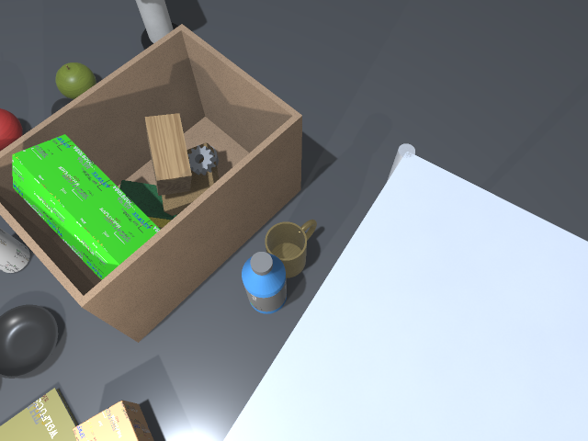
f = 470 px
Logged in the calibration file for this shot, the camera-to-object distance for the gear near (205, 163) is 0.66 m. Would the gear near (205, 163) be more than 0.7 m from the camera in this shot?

No

